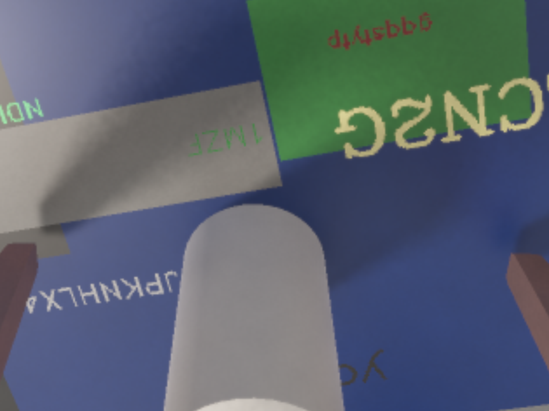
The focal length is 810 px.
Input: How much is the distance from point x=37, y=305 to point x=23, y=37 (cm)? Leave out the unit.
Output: 6.2
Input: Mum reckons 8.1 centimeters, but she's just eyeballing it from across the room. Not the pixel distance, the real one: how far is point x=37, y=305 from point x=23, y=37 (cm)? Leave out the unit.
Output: 6.2
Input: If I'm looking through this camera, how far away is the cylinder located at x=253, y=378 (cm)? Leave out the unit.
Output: 12.1
